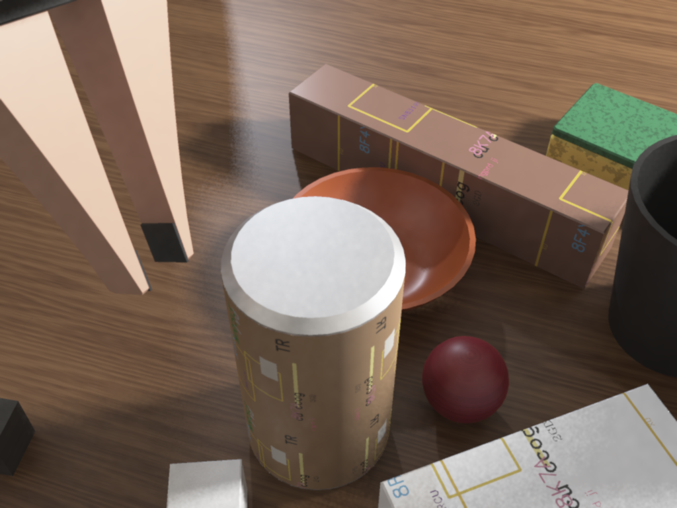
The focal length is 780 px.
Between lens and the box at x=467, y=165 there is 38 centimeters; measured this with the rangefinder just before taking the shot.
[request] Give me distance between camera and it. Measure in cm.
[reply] Using the given value, 38 centimeters.
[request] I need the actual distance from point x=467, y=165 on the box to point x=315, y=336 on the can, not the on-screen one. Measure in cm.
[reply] It comes to 17.8 centimeters.
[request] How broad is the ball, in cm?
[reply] 3.5 centimeters wide.
